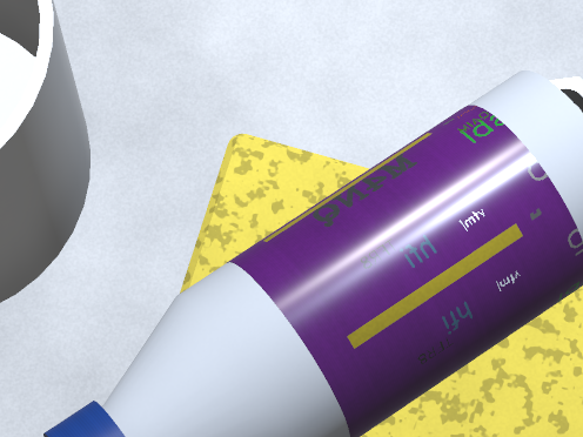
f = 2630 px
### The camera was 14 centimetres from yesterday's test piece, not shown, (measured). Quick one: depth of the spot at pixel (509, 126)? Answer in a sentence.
Measured from the camera, the spot at pixel (509, 126) is 58 centimetres away.

